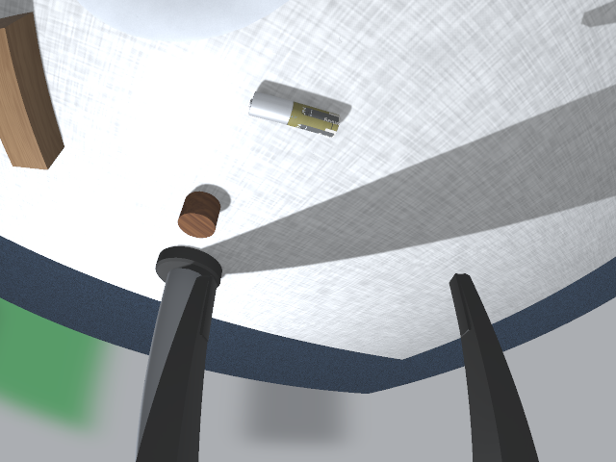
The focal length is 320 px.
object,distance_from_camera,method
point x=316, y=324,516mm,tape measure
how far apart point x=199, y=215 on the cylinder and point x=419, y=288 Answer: 303mm
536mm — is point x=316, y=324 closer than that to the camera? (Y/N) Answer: Y
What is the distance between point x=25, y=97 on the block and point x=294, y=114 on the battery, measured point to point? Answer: 203mm
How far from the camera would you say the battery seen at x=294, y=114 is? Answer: 198mm
